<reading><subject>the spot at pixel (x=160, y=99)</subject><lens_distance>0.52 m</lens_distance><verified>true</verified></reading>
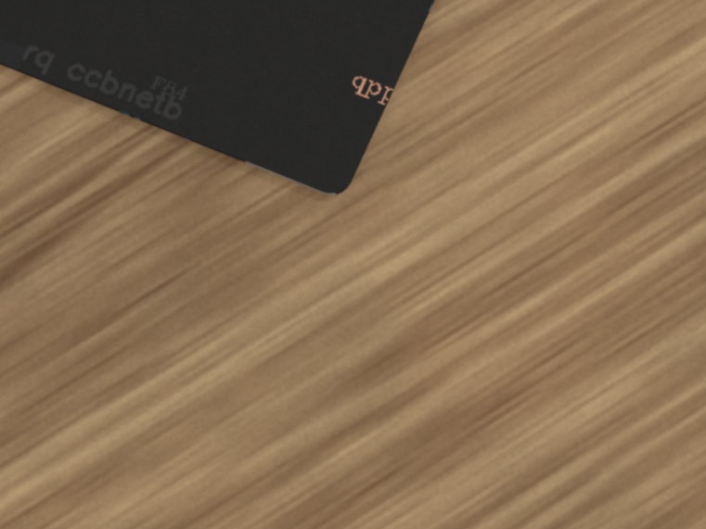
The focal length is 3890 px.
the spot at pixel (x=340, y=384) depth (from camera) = 0.51 m
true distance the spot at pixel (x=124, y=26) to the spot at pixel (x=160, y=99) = 0.01 m
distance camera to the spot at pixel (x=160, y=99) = 0.52 m
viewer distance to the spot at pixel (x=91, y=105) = 0.52 m
